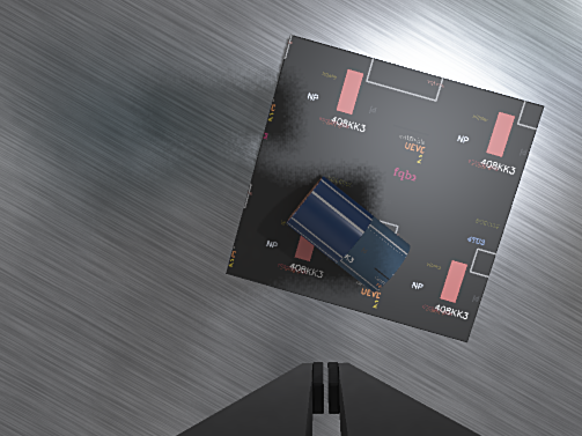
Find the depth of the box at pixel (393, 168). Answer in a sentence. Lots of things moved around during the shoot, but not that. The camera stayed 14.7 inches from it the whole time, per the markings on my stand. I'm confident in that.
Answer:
Seen from the camera, the box at pixel (393, 168) lies at a depth of 14.7 inches.
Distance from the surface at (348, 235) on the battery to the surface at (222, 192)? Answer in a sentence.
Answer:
The straight-line distance between the surface at (348, 235) on the battery and the surface at (222, 192) is 3.7 inches.
